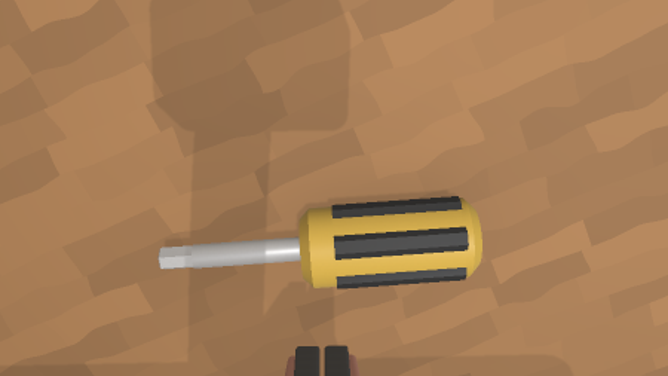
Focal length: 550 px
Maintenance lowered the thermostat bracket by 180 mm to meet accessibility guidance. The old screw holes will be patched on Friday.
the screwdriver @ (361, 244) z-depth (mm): 155
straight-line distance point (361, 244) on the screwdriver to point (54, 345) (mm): 118
